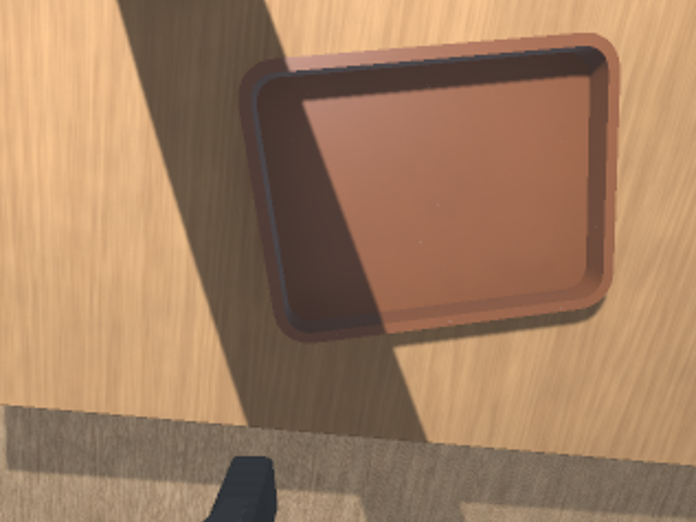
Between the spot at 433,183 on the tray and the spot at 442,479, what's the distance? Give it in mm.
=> 1300
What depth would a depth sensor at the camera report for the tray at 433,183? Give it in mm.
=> 375
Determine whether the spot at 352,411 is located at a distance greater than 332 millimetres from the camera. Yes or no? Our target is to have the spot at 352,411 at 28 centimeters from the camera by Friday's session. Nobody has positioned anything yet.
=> yes
